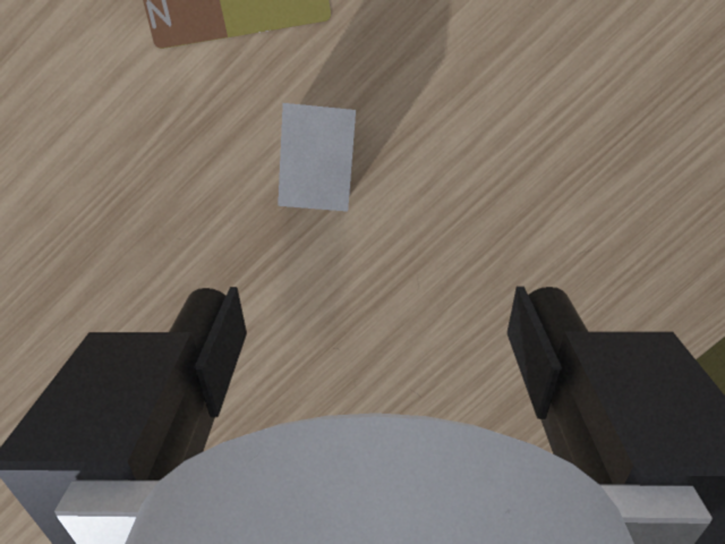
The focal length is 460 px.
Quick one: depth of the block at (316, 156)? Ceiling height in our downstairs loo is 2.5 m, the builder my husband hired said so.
Depth: 0.192 m.
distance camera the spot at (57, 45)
0.218 m or so.
